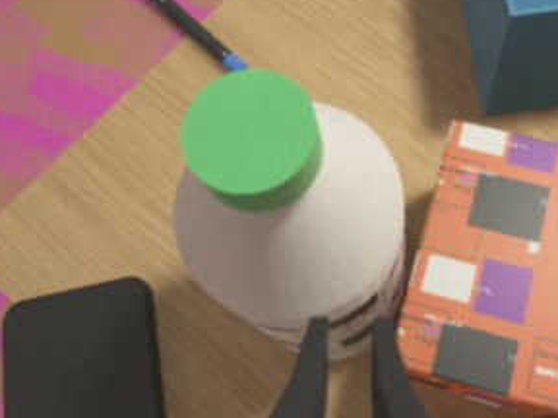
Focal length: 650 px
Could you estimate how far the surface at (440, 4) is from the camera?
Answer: 33.5 centimetres
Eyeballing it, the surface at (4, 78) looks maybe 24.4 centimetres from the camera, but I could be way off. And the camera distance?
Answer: 36.8 centimetres
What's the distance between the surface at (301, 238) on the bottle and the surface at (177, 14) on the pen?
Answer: 22.7 centimetres
